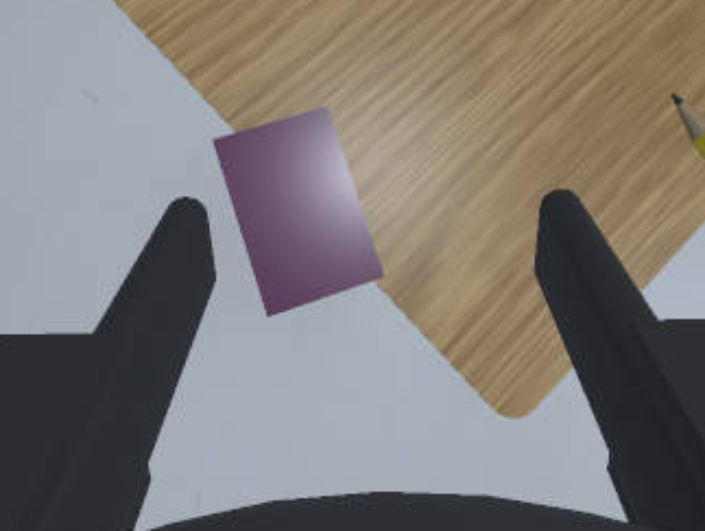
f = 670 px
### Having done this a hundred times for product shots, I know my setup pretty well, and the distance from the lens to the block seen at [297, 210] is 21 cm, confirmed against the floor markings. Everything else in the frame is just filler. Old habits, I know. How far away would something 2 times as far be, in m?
Going by the figure you gave, it's 0.42 metres.

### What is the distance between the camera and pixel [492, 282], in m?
The camera is separated from pixel [492, 282] by 0.242 metres.

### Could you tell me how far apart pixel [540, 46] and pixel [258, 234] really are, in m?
Pixel [540, 46] and pixel [258, 234] are 0.131 metres apart.

